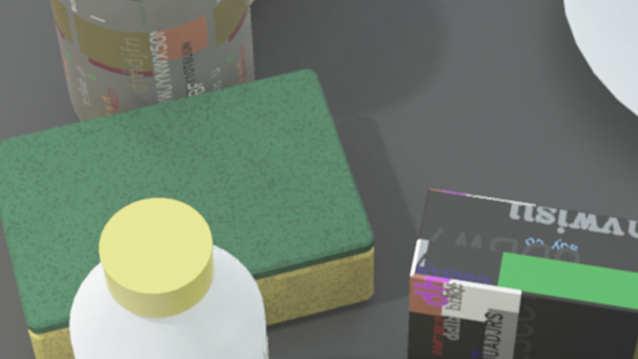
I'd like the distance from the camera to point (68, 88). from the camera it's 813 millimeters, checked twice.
813 millimeters
